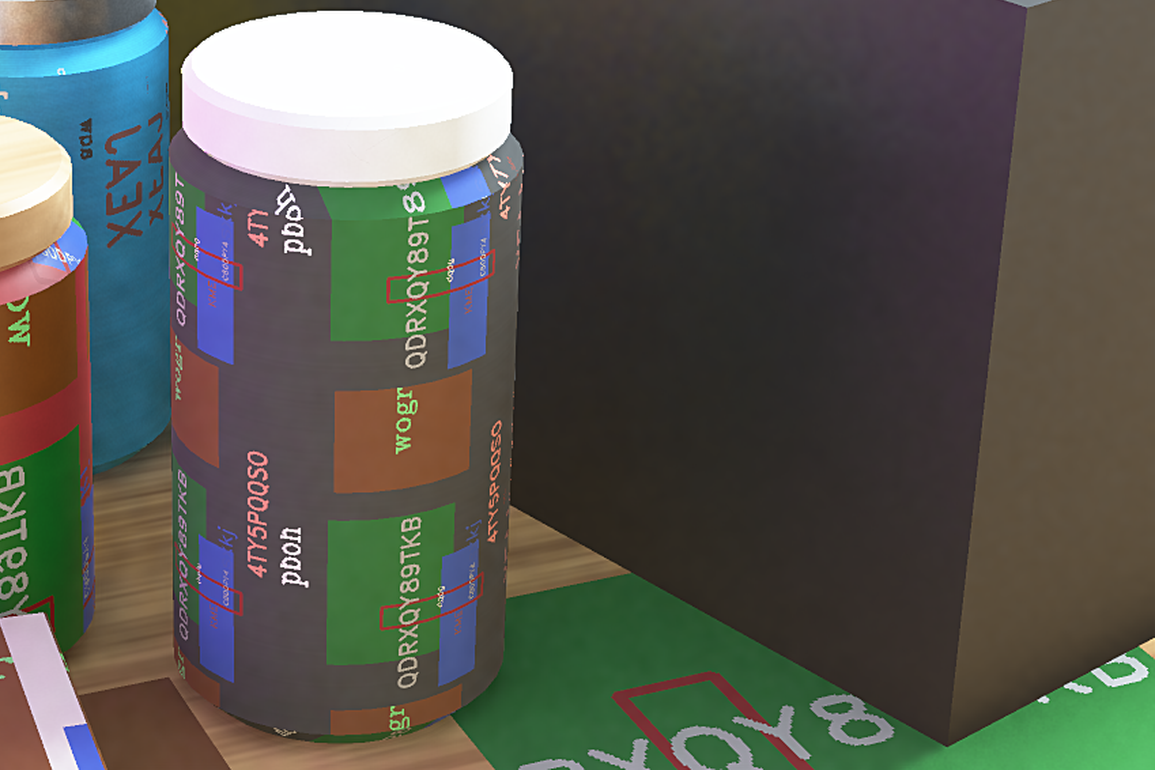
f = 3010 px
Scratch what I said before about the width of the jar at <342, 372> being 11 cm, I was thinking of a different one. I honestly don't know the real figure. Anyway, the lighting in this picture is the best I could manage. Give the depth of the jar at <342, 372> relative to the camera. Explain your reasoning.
Physical size ≈ 7.2 cm
Edge pixels: (172, 377), (513, 377)
Size in the image = 513 − 172 = 341 px
Distance from the camera = focal length × physical size ÷ size in the image = 3010 × 7.2 ÷ 341 = 63.6 cm
